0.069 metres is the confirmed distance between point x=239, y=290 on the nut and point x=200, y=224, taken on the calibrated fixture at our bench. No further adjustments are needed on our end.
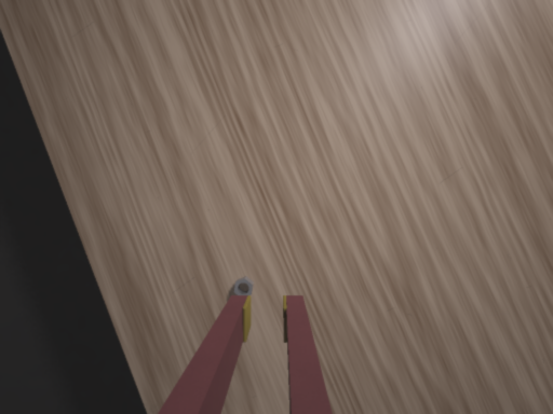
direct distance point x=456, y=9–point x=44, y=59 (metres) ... 0.387
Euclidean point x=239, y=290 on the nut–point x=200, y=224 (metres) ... 0.069
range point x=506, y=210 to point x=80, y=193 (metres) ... 0.387
